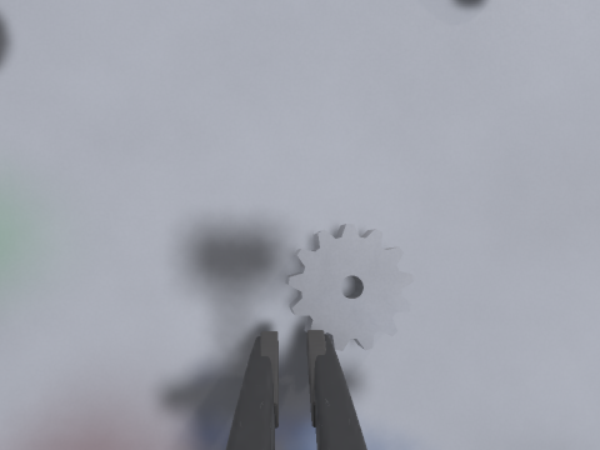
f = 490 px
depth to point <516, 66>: 6.7 inches
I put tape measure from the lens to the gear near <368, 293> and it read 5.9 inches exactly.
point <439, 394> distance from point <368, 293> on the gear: 1.7 inches
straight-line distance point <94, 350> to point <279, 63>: 4.2 inches
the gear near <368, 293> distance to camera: 5.9 inches
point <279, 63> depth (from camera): 6.3 inches
